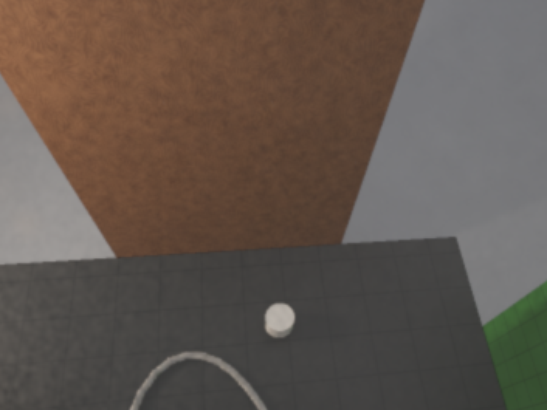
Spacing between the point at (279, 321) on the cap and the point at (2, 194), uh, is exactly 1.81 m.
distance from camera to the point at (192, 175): 1.11 m
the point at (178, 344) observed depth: 0.55 m
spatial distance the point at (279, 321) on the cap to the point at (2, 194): 1.81 m
